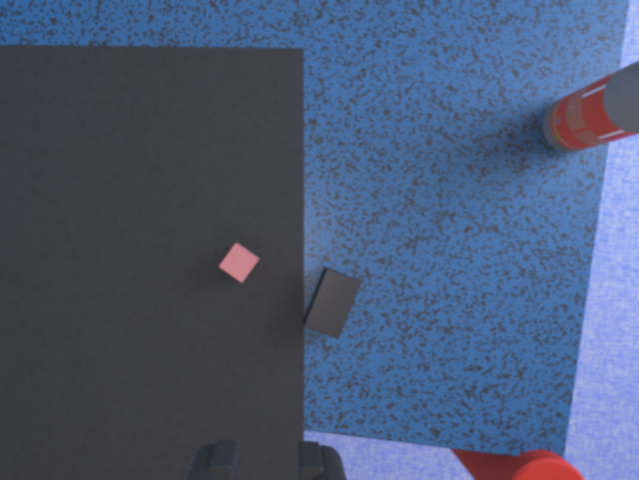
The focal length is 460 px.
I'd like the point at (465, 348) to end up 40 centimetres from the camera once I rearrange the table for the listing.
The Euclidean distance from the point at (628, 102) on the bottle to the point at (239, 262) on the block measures 36.2 centimetres.
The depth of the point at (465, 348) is 49.8 centimetres.
